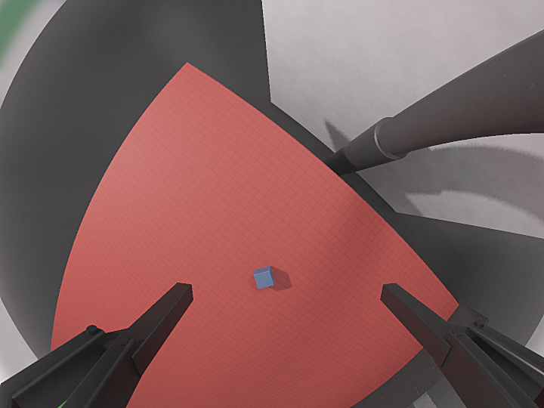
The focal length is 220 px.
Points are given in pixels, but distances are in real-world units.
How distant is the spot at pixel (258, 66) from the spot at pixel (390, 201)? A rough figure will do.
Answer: Looks like 109 cm.
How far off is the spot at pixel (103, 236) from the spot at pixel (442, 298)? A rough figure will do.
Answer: Looks like 87 cm.
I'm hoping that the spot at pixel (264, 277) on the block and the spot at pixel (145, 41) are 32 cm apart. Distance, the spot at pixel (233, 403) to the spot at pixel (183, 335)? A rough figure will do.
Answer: Just about 28 cm.
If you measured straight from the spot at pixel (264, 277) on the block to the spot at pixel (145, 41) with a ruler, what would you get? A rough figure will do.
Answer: They're about 183 cm apart.
